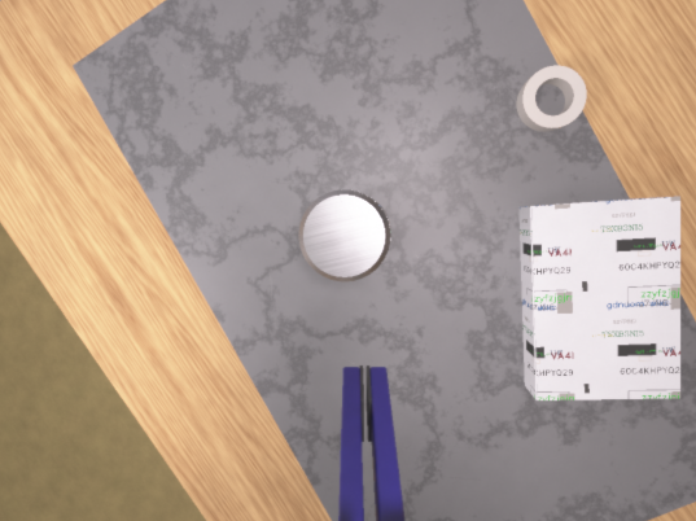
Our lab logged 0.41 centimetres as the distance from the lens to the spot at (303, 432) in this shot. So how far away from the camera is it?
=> It looks closer to 45.4 centimetres, so I'd double-check that 0.41 centimetres.
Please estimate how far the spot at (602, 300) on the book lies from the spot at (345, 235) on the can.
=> about 23.8 centimetres
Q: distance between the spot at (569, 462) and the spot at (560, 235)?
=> about 22.8 centimetres
